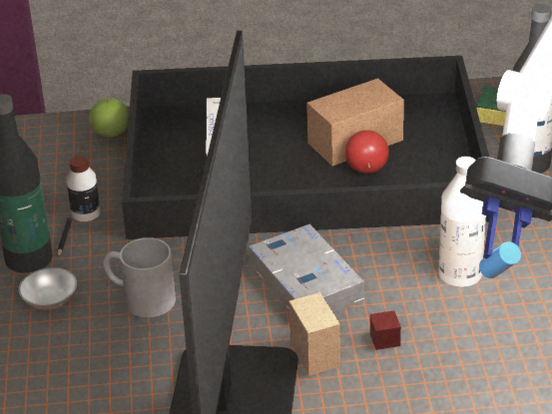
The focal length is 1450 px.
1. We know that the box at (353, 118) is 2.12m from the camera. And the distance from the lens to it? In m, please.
That's 2.12m.
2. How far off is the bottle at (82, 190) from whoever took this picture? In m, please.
2.03m from the camera.
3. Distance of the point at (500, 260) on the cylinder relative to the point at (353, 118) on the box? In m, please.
Straight line: 0.58m.
